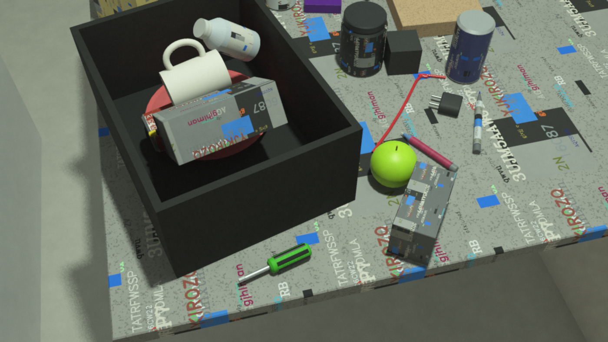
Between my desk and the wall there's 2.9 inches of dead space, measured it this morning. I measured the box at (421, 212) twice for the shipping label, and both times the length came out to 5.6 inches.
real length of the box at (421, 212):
5.6 inches
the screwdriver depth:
36.1 inches
